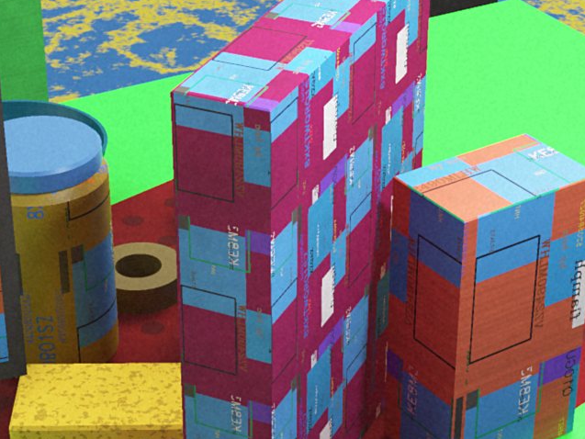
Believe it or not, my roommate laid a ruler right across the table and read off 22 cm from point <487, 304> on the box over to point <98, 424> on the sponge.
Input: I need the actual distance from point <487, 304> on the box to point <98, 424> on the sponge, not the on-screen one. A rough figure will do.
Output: 22 cm
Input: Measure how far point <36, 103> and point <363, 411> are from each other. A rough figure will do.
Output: 42 cm
